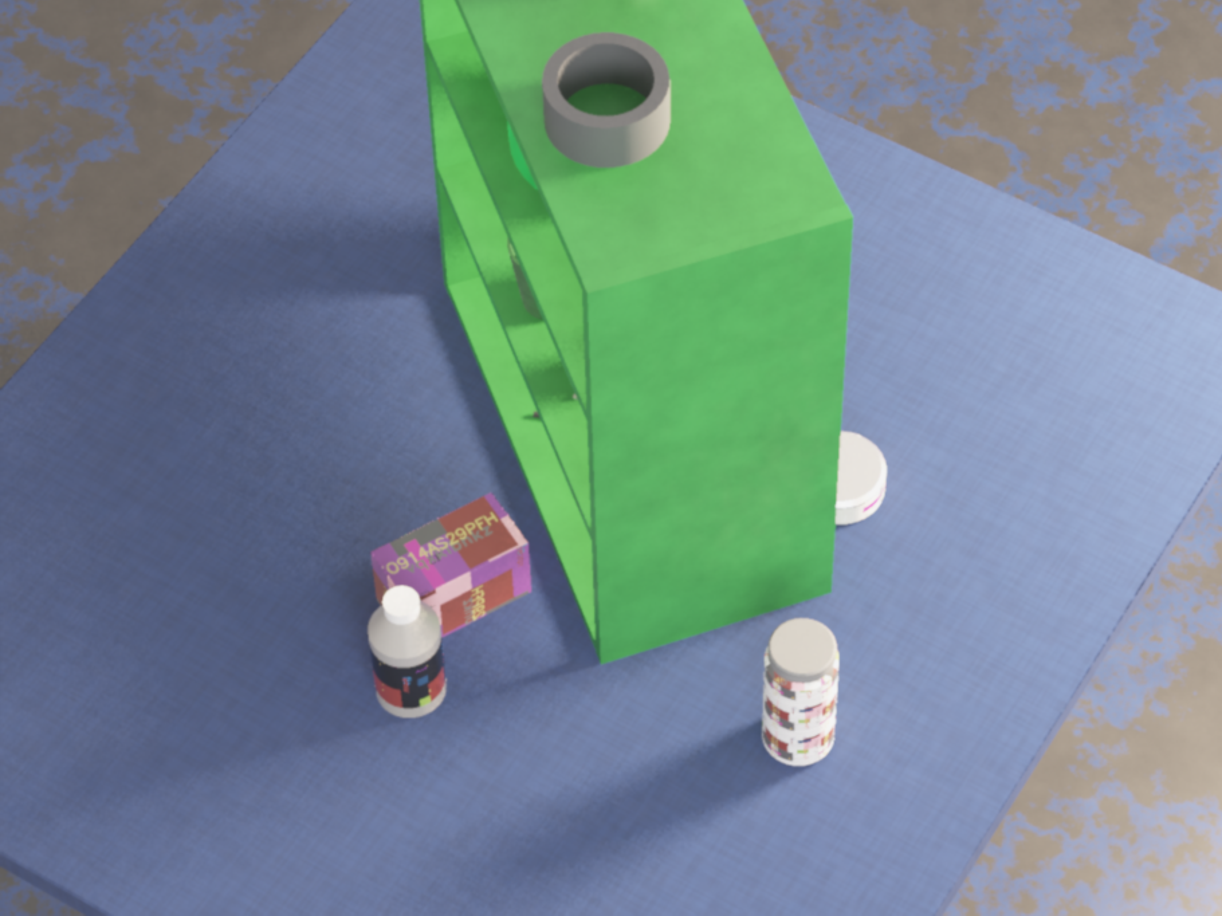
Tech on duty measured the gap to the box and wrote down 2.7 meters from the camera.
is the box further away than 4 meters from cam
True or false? false
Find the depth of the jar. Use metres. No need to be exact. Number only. 2.6
